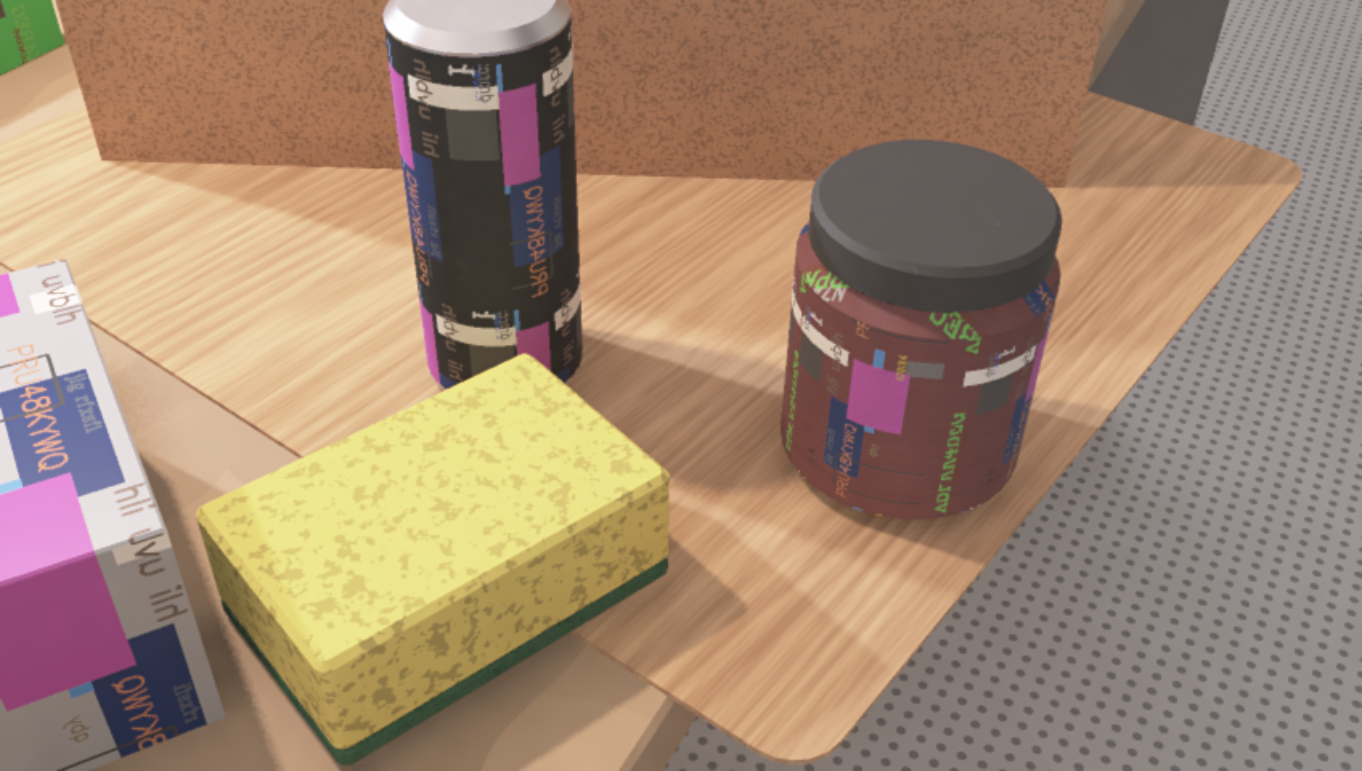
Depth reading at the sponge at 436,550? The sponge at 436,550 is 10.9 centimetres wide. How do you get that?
True span = 10.9 cm (as stated)
Endpoints: (375, 425), (519, 662)
Span in the image = sqrt((519 - 375)^2 + (662 - 425)^2) = 277 px
Focal length ≈ 1380 px
Distance from the camera = focal length * true span / span in the image = 1380 * 10.9 / 277 = 54.3 cm
